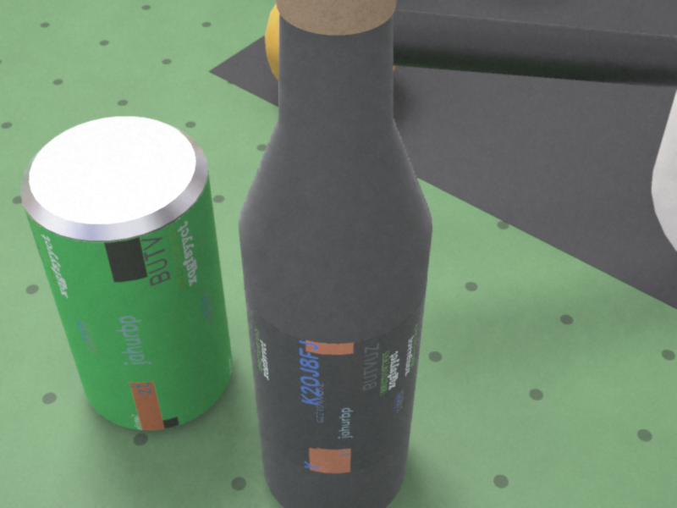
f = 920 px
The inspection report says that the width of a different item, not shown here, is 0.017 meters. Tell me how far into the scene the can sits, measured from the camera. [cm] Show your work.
Actual size ≈ 6.4 cm
Edges: (54, 299), (218, 246)
Size in the image = √((218 - 54)² + (299 - 246)²) = 172 px
Distance from the camera = focal length × actual size / size in the image = 920 × 6.4 / 172 = 34.2 cm
